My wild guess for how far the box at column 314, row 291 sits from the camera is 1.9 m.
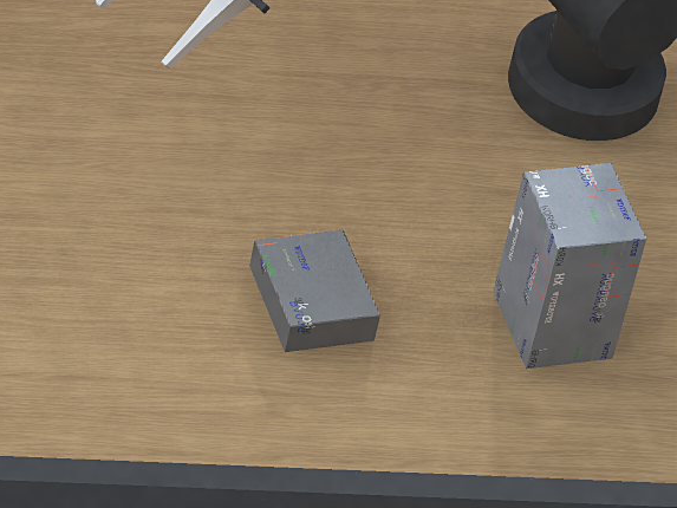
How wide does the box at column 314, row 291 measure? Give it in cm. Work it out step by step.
Distance from the camera ≈ 360.2 cm
Endpoints: (263, 297), (365, 284)
Apparent size = √((365 - 263)² + (297 - 284)²) = 103 px
Focal length ≈ 4960 px
Actual size = distance from the camera × apparent size / focal length = 360.2 × 103 / 4960 = 7.5 cm
